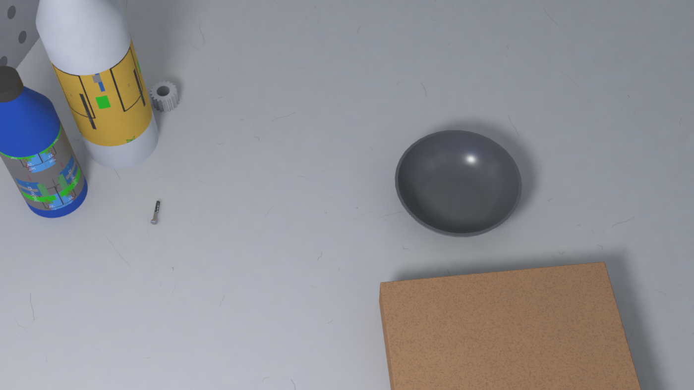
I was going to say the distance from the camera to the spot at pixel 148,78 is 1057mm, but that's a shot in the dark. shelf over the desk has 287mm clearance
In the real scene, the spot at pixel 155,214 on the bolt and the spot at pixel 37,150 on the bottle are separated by 138mm, point to point.
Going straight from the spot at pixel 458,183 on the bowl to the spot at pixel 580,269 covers 159mm.
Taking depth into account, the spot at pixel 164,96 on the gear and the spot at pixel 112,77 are 140mm apart.
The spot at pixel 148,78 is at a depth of 1020mm.
